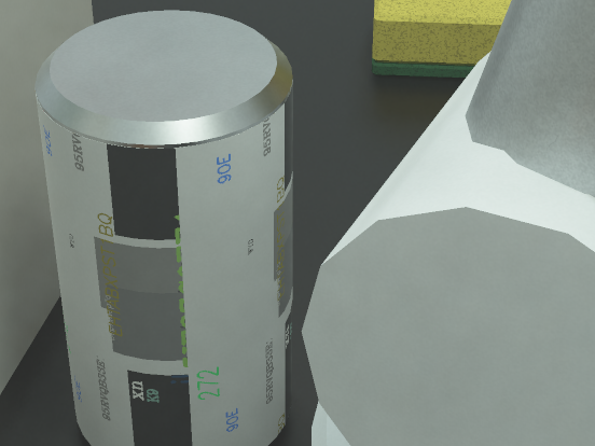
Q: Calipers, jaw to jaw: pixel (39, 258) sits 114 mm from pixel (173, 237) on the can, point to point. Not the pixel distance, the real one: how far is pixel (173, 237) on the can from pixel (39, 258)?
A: 114 mm
